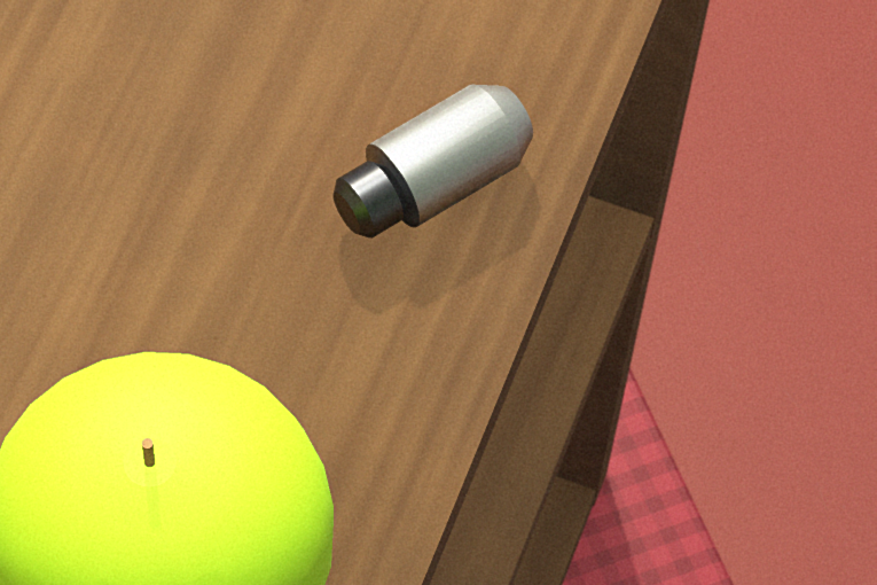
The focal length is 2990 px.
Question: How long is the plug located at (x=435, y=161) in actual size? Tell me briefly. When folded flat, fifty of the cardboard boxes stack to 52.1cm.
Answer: The longest visible dimension of the plug located at (x=435, y=161) is 5.4cm.

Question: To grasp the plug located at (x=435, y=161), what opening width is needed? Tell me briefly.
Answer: The plug located at (x=435, y=161) has a width of 2.4cm.

